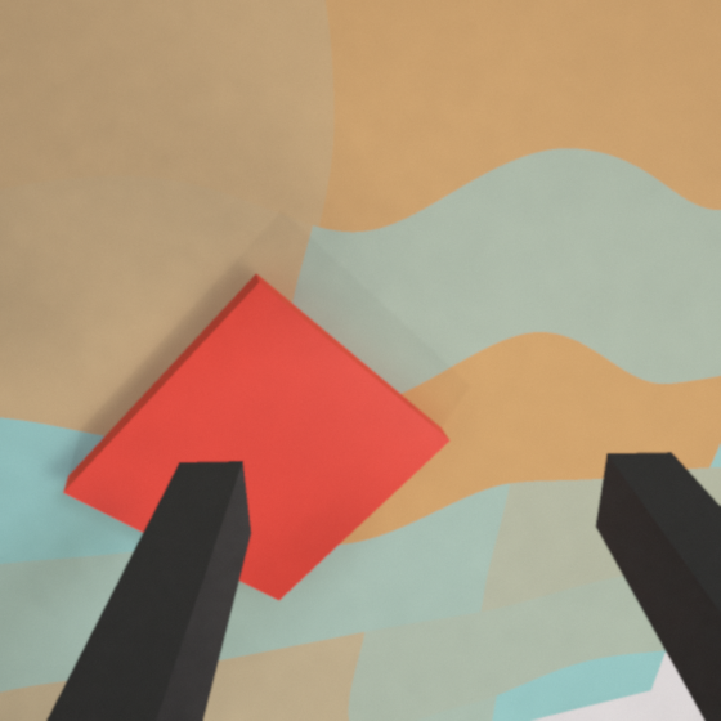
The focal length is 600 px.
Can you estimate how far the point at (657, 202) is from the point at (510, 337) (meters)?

0.053 meters.

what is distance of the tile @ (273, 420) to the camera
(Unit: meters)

0.155 meters.

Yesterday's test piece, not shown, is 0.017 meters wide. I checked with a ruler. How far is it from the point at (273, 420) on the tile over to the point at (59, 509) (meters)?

0.063 meters.

